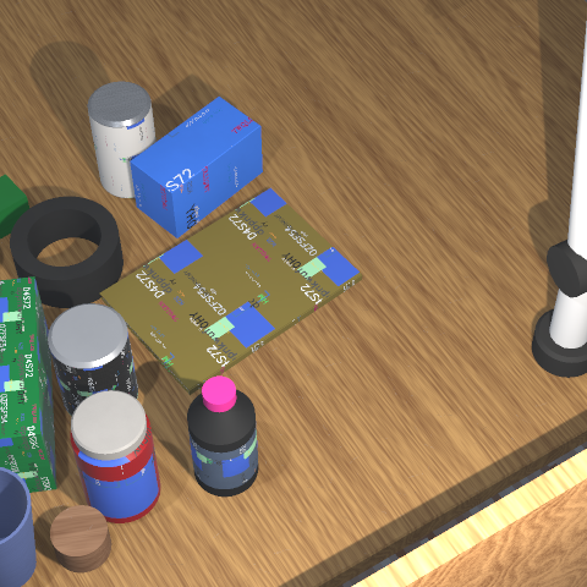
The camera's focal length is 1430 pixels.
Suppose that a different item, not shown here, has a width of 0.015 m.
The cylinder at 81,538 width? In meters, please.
0.05 m

